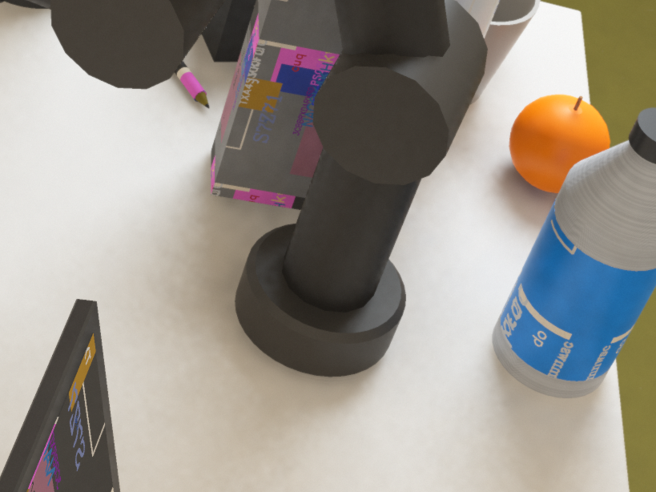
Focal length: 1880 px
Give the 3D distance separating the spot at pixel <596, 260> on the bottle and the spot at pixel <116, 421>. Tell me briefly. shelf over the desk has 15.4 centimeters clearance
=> About 26.3 centimeters apart.
